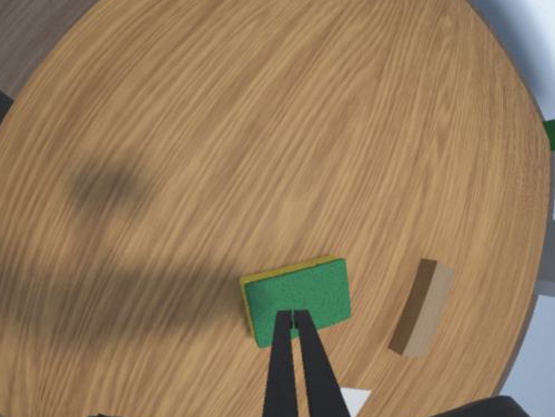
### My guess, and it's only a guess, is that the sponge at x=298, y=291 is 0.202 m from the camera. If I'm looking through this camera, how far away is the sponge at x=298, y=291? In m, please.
0.229 m

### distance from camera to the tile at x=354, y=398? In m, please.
0.277 m

